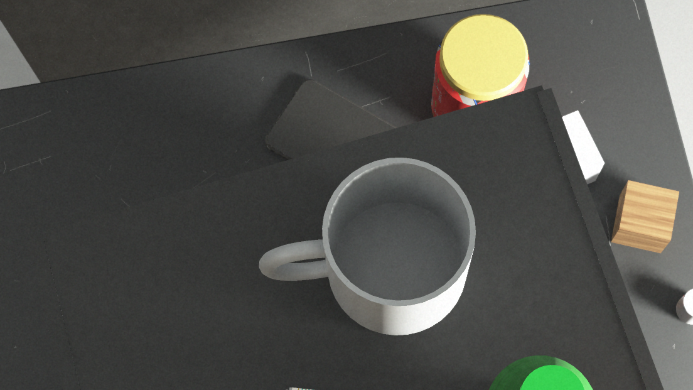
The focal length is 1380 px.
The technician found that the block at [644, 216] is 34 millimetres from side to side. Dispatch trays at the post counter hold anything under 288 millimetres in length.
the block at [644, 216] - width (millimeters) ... 34
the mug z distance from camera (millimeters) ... 595
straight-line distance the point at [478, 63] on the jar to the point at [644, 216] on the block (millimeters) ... 139
